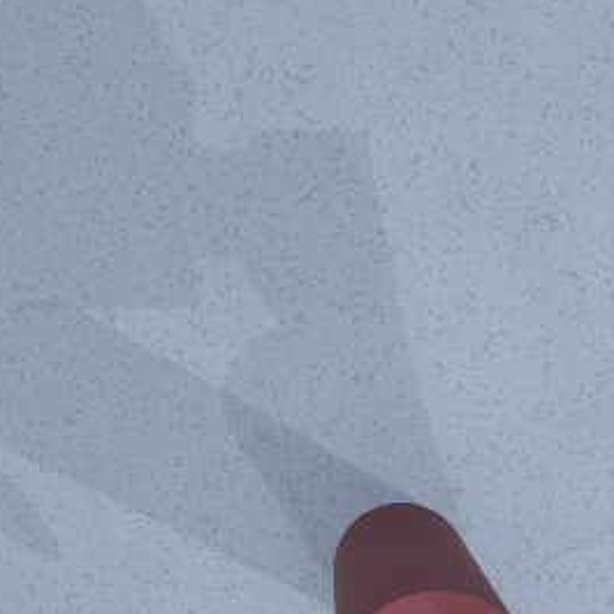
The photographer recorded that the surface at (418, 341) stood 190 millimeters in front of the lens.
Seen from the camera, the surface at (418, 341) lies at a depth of 190 millimeters.
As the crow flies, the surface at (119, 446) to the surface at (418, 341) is 74 millimeters.
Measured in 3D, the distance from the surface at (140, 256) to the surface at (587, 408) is 109 millimeters.
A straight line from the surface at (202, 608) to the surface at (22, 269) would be 90 millimeters long.
